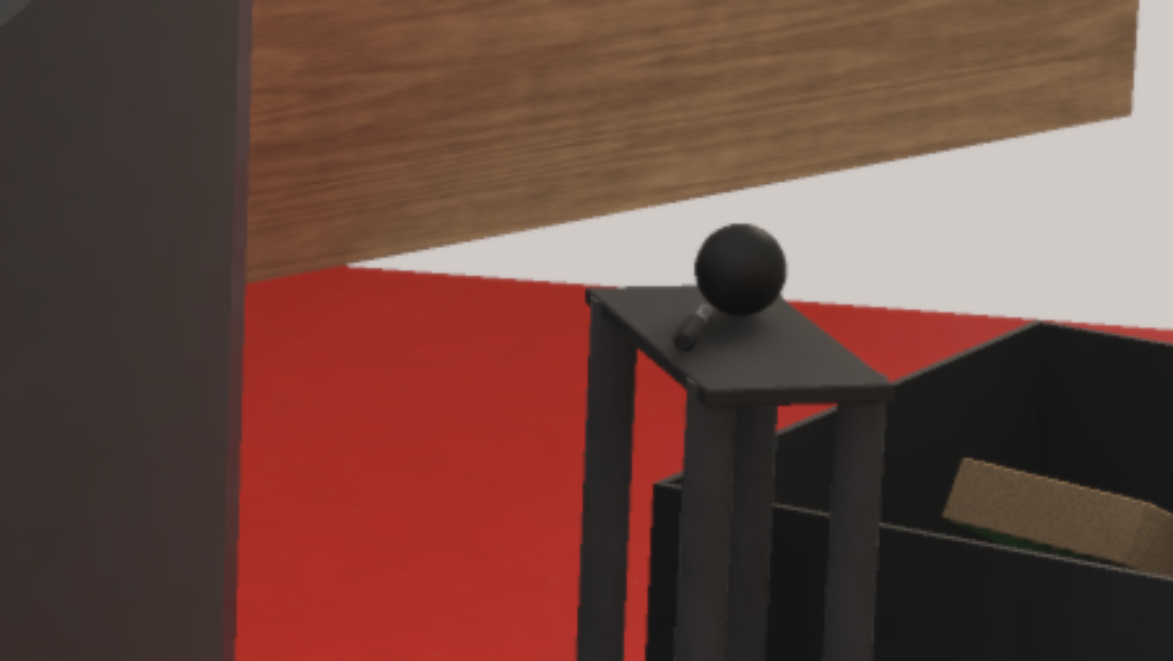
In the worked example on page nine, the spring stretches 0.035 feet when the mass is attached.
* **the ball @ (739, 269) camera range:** 9 feet
